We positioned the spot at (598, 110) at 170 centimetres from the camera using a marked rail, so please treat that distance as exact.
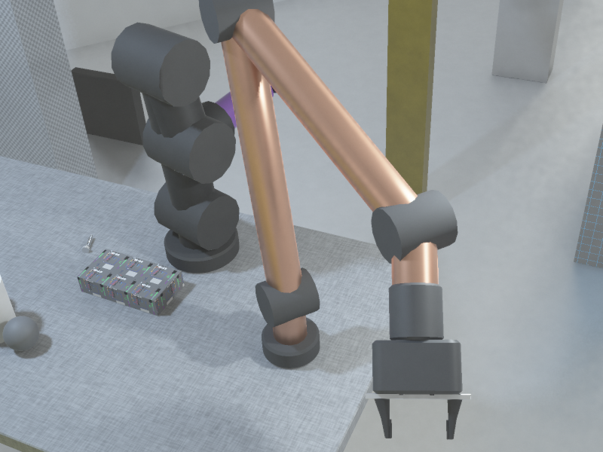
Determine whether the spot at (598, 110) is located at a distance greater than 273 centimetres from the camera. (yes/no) No.
